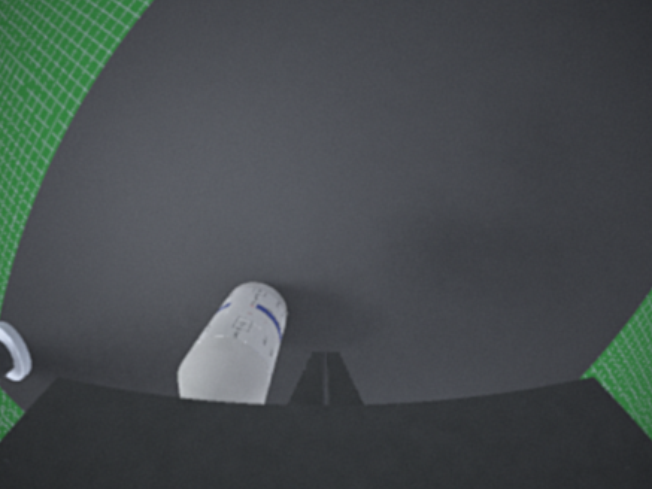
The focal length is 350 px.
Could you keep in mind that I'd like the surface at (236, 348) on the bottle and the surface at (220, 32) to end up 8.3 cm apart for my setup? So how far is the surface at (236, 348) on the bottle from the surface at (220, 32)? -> Approximately 27.6 cm.
